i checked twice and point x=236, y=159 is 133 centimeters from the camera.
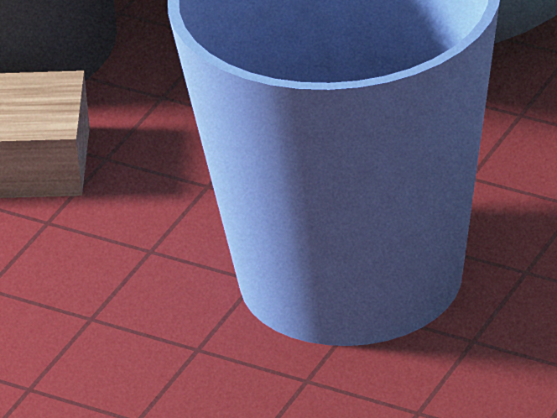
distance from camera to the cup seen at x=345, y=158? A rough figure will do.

The camera is 131 centimeters from the cup seen at x=345, y=158.

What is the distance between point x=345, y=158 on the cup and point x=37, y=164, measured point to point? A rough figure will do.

16 centimeters

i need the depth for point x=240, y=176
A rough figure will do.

The depth is 133 centimeters.

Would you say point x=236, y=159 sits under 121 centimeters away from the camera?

Nope

